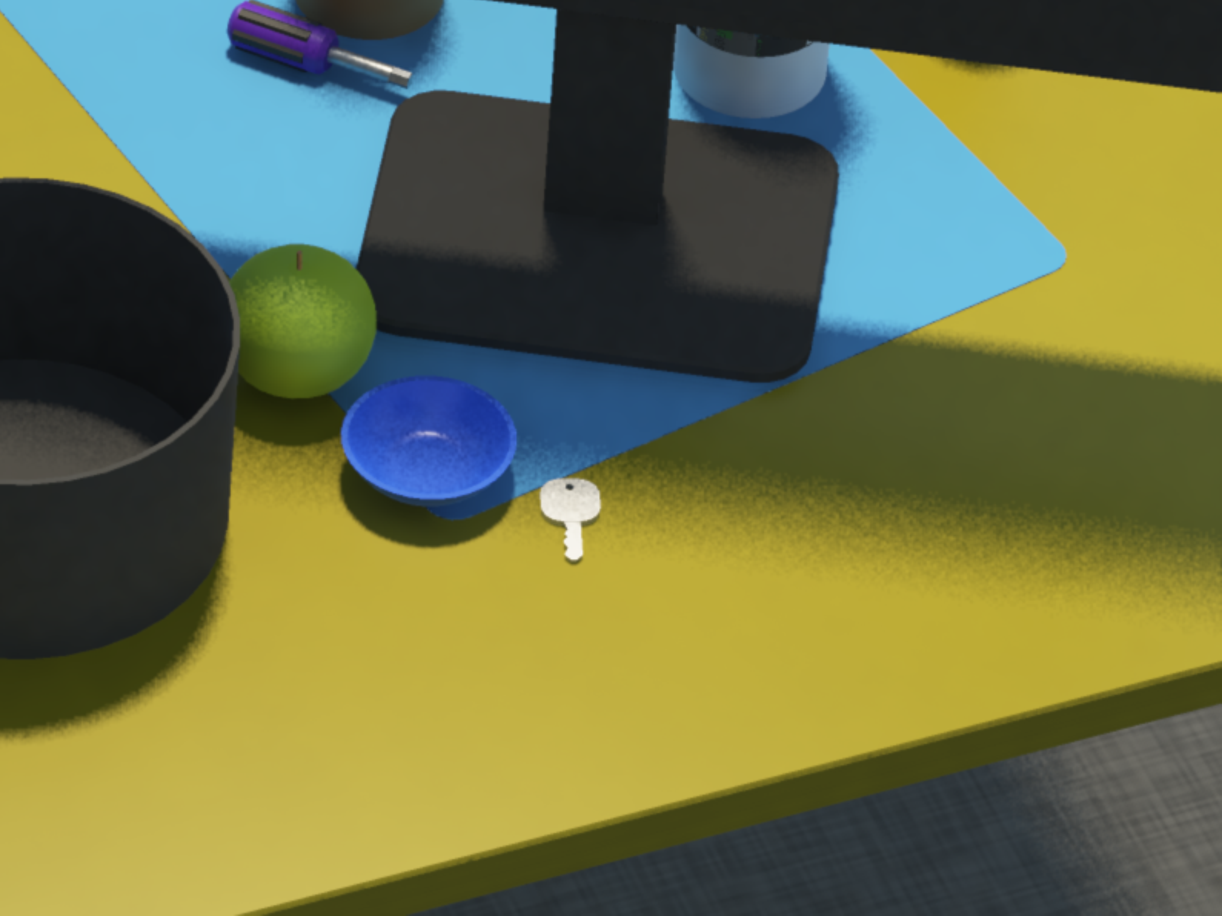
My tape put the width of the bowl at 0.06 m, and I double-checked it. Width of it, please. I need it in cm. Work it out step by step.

Real span ≈ 6.0 cm, as given
No estimate is needed, so the answer is 6.0 cm.
